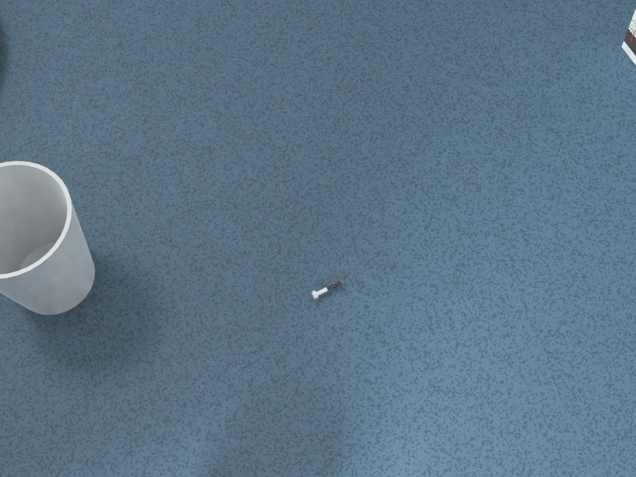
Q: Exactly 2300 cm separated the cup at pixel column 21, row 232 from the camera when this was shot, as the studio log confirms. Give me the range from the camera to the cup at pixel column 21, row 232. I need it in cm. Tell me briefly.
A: I think there's been a mix-up: it looks like 69.7 cm, not 2300 cm.
